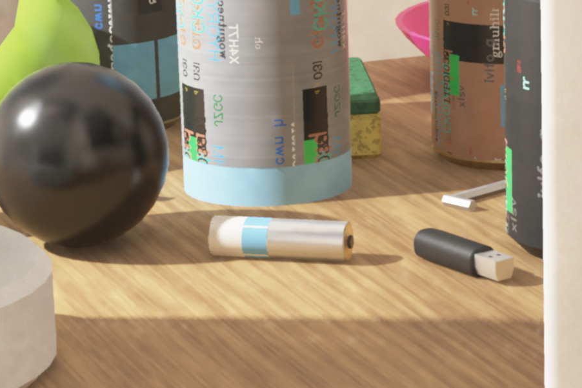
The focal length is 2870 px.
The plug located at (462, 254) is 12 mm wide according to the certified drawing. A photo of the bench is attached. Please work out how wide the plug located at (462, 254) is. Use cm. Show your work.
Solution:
Real span ≈ 1.2 cm, as given
No estimate is needed, so the answer is 1.2 cm.
